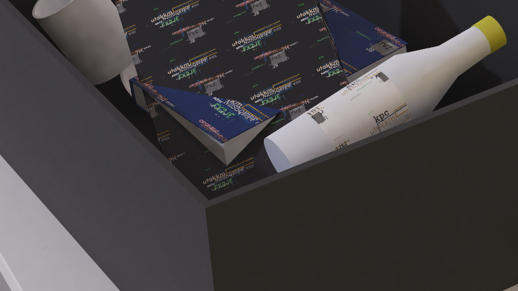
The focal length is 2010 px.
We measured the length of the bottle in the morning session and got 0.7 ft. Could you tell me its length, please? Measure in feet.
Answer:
0.7 ft
